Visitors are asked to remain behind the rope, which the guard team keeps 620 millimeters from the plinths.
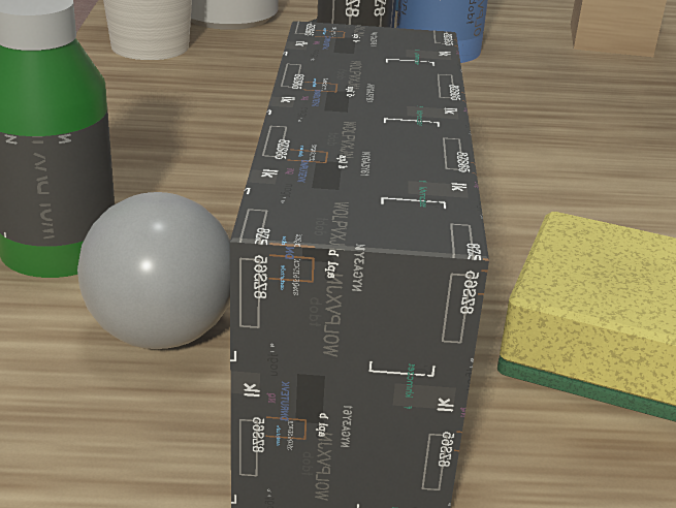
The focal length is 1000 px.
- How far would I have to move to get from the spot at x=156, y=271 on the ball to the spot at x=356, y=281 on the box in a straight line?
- 102 millimeters.
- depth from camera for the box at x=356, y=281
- 256 millimeters.
